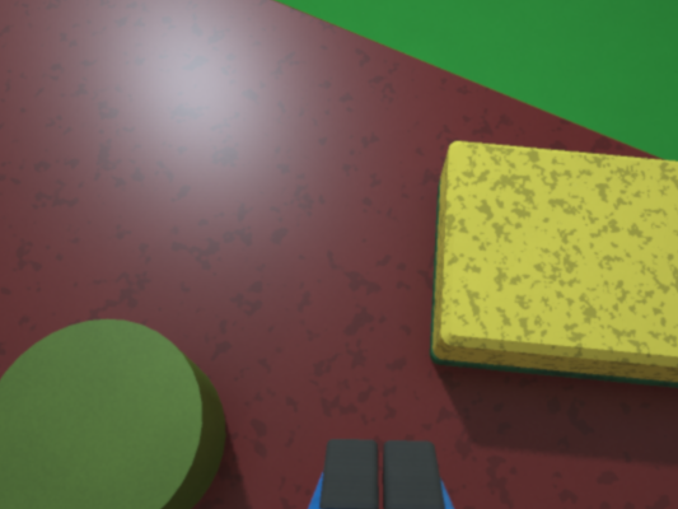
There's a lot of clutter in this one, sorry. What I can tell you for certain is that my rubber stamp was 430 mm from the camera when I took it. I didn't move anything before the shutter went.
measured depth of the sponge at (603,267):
150 mm
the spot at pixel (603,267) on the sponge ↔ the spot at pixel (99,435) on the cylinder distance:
122 mm
